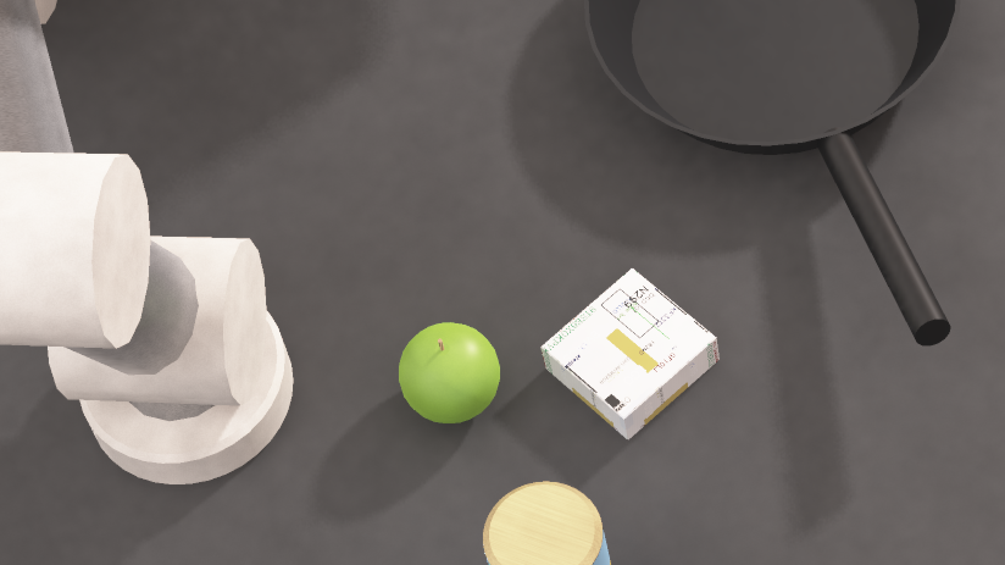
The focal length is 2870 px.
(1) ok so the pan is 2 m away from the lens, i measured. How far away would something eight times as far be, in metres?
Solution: 16 m.
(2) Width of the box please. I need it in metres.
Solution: 0.09 m.
